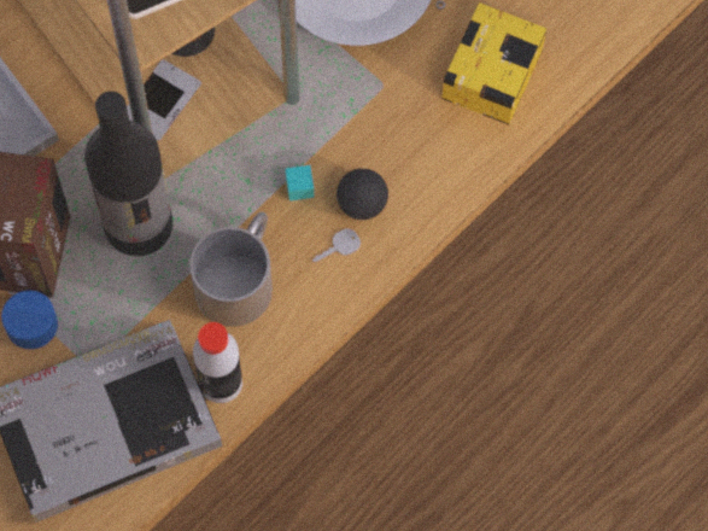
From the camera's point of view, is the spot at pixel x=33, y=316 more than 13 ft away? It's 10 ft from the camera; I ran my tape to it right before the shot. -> no
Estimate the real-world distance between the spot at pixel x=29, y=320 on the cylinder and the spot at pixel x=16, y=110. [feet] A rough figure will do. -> about 1 ft
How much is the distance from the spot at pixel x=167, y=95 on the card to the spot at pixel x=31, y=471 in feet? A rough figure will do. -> about 2 ft
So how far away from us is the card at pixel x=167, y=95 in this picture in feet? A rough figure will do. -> about 11 ft
